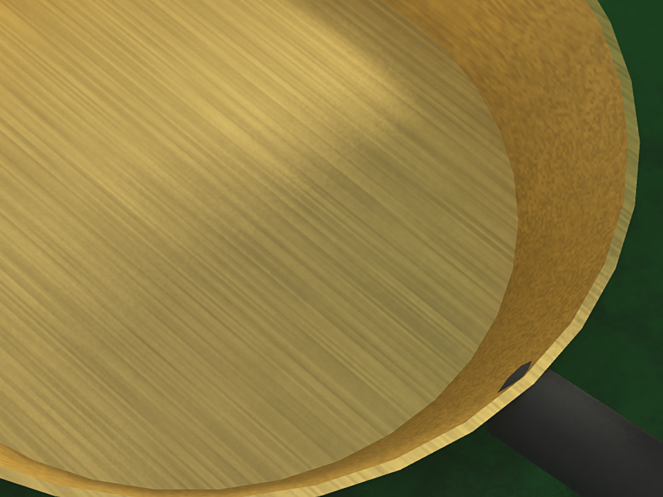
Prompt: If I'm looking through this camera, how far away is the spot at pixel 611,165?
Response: Approximately 58.5 cm

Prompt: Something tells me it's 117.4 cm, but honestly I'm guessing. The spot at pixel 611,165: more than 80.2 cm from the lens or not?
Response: No

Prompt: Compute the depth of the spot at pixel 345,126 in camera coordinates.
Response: Approximately 63.1 cm

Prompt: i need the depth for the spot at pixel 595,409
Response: Approximately 53.4 cm

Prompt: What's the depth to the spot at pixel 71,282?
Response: Approximately 59.6 cm

